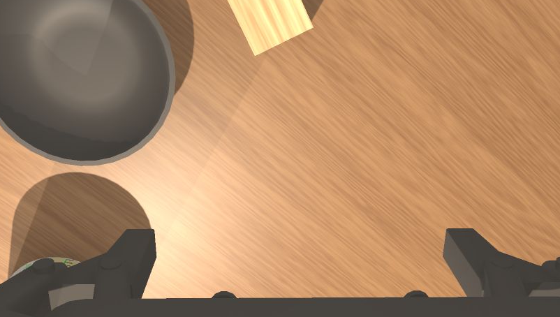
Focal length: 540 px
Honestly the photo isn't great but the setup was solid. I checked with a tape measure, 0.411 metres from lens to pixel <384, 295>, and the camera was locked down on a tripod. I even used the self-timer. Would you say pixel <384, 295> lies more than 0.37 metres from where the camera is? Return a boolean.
True
